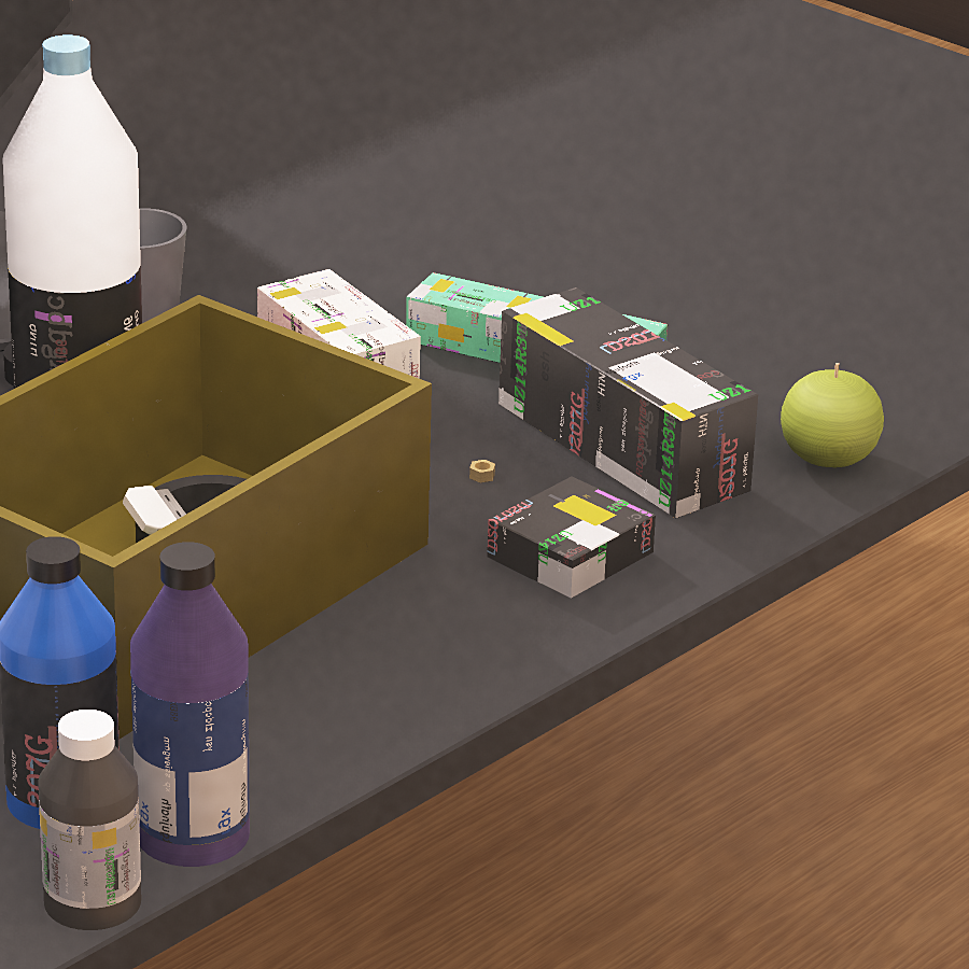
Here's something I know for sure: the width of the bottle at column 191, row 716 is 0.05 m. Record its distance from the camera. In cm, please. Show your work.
Physical size ≈ 5.0 cm (given)
Opposite edges: (133, 705), (248, 702)
Apparent size = √((248 − 133)² + (705 − 702)²) = 115 px
Focal length ≈ 3260 px
Depth = focal length × physical size ÷ apparent size = 3260 × 5.0 ÷ 115 = 141.7 cm
